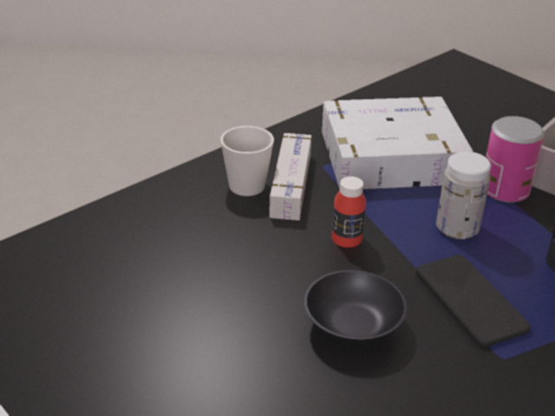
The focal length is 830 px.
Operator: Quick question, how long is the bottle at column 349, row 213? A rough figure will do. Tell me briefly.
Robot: It's about 10 centimetres long.
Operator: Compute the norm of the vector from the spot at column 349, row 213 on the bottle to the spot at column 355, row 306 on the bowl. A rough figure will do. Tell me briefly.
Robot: Straight line: 14 centimetres.
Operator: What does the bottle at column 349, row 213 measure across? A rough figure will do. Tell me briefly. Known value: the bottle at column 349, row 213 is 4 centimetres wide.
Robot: 4 centimetres wide.
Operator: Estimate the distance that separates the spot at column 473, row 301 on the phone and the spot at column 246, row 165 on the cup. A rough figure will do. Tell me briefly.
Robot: It comes to 37 centimetres.
